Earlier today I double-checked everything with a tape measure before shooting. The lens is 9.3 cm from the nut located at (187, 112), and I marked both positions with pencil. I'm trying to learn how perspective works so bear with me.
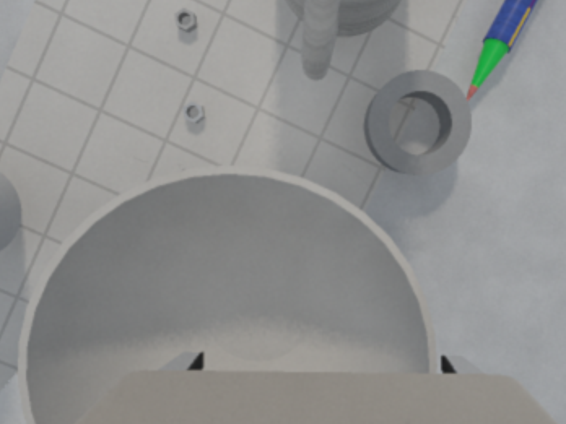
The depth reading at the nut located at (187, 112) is 9.3 cm.
